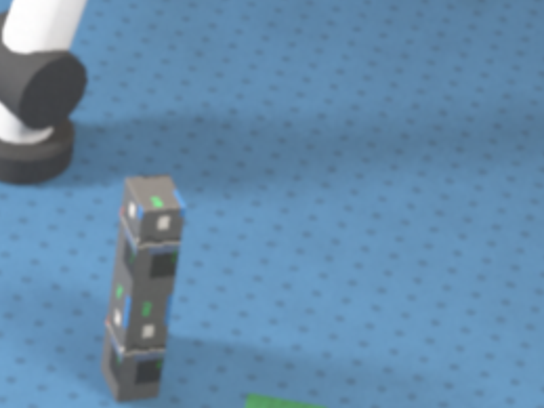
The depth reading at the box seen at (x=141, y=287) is 2.67 m.
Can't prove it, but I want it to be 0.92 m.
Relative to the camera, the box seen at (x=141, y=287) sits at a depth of 2.67 m.
